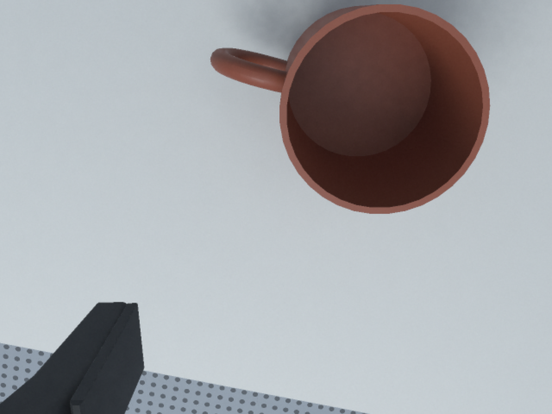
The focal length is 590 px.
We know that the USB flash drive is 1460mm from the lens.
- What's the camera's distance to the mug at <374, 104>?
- Looks like 344mm.
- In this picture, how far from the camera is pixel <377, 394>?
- The camera is 412mm from pixel <377, 394>.
